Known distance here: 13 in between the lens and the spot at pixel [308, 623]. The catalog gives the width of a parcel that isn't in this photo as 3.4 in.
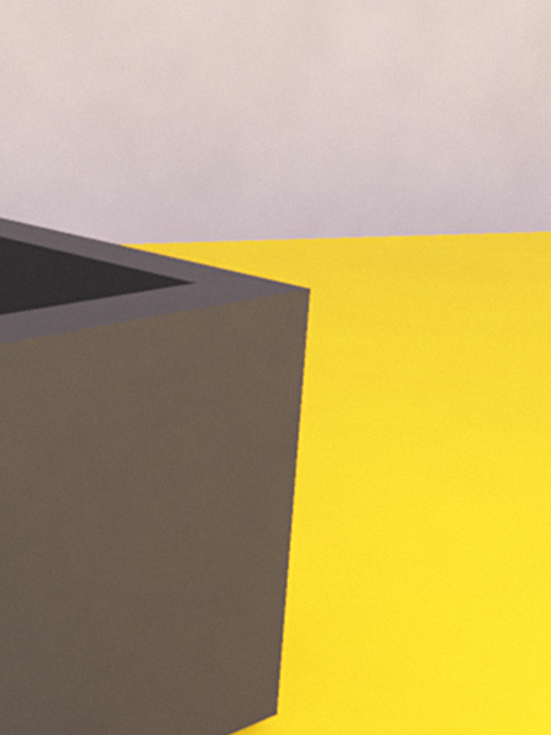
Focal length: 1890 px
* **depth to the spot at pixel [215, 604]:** 10.6 in
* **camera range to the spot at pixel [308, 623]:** 13 in
